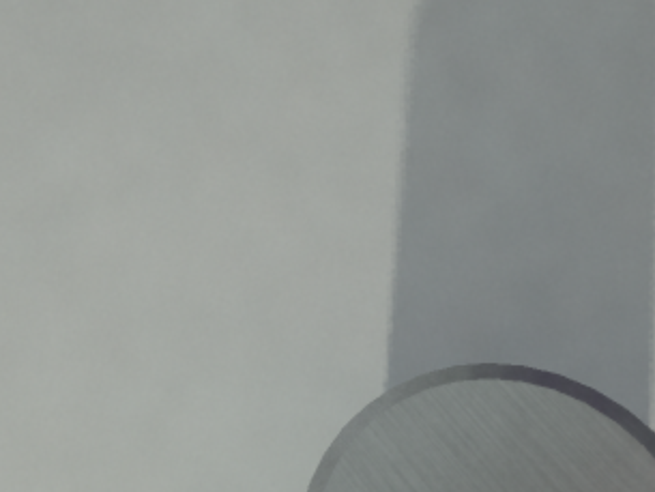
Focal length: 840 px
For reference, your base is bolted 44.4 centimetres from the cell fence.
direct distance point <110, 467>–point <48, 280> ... 7.9 centimetres.
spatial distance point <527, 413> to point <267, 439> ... 13.6 centimetres.
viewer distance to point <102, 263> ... 31.5 centimetres.
